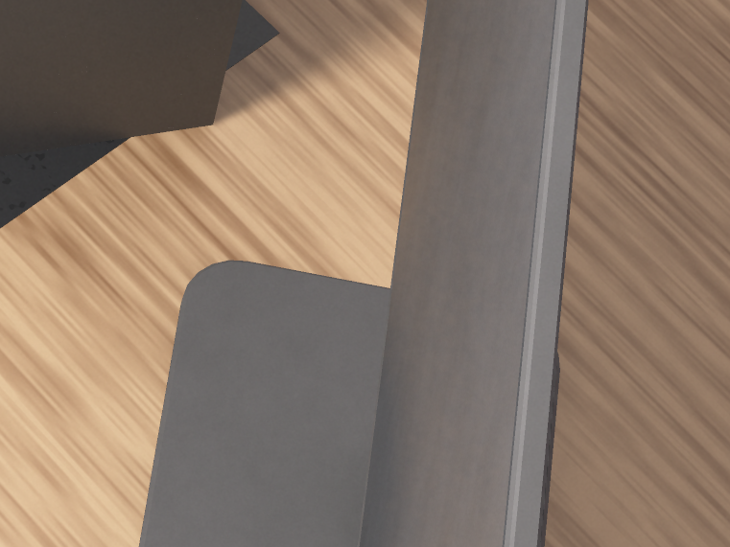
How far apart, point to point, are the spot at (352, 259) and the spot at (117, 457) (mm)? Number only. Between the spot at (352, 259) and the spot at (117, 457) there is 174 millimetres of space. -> 174
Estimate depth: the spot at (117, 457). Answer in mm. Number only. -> 1434
